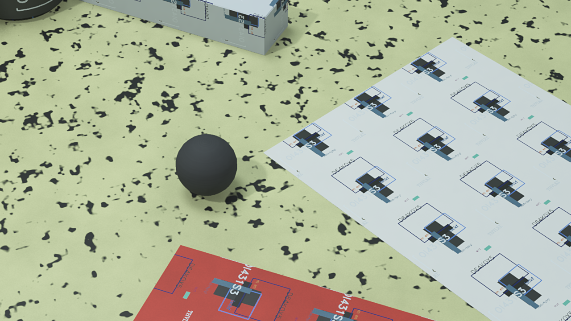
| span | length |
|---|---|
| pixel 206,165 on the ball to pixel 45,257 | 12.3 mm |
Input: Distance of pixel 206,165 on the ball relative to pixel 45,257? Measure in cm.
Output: That 12.3 mm doesn't fit this picture. I'd estimate 12.3 centimeters.
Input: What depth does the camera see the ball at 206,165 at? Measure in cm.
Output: It's roughly 77.3 centimeters from the lens.
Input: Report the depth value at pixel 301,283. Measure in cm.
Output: Roughly 71.7 centimeters.
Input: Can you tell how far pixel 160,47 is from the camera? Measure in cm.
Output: I'd estimate 92.8 centimeters.
